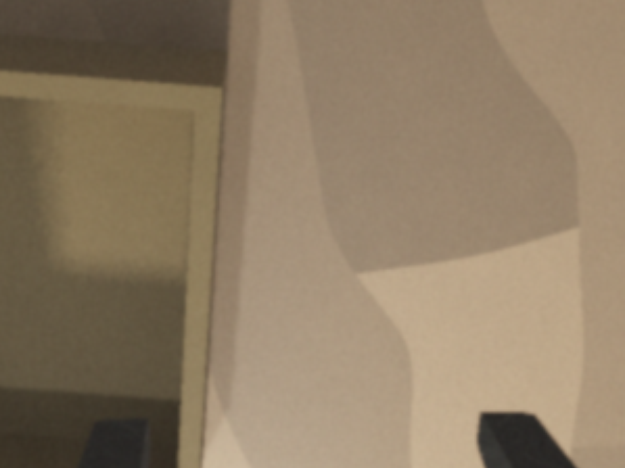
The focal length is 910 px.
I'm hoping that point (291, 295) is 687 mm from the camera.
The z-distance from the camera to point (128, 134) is 177 mm.
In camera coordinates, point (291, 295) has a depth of 197 mm.
